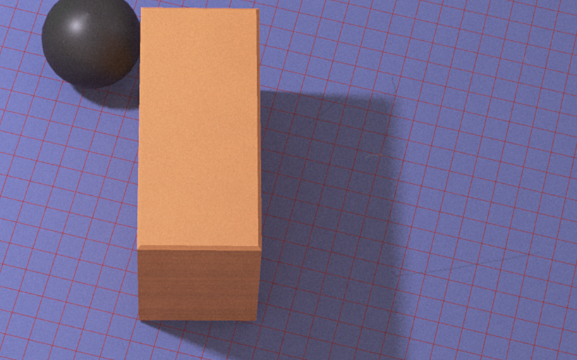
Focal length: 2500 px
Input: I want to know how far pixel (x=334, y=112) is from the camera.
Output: 43.3 inches
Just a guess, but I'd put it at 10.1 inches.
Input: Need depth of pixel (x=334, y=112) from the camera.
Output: 43.3 inches
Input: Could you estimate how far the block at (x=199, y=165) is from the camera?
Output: 39.6 inches
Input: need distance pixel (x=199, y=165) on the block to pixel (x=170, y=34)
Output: 2.4 inches
